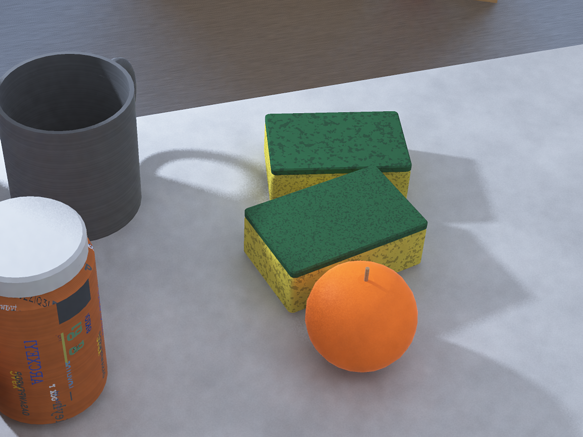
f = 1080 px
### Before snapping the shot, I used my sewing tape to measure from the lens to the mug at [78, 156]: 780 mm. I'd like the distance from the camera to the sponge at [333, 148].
872 mm.

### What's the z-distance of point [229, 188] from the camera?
892 mm.

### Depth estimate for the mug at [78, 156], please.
780 mm.

